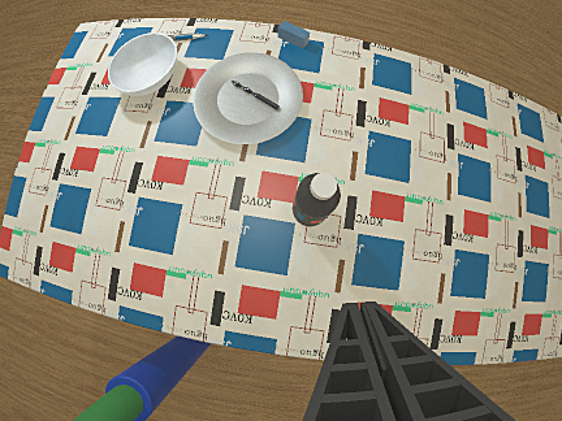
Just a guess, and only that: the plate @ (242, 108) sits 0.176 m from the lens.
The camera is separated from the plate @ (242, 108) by 0.526 m.
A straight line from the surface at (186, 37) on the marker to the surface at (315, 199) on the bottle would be 0.446 m long.
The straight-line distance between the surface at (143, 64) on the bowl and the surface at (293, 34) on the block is 0.3 m.
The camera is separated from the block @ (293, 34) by 0.532 m.
